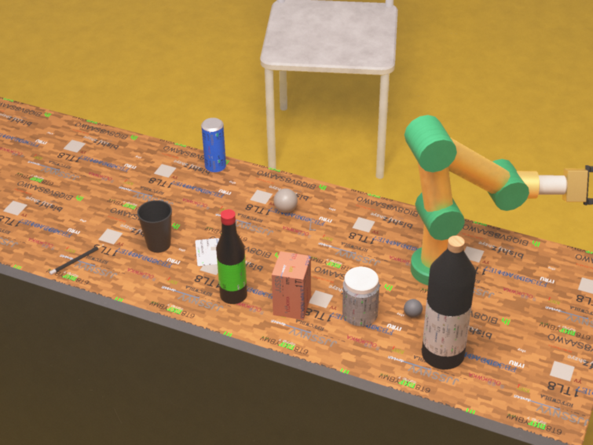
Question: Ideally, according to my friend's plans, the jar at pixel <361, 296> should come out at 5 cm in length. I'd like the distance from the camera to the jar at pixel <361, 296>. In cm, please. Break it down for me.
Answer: Real span: about 12.5 cm
Opposite edges: (360, 325), (361, 267)
Span in the image = sqrt((361 - 360)^2 + (325 - 267)^2) = 58 px
Focal length: about 1070 px
Depth = focal length * real span / span in the image = 1070 * 12.5 / 58 = 230.6 cm
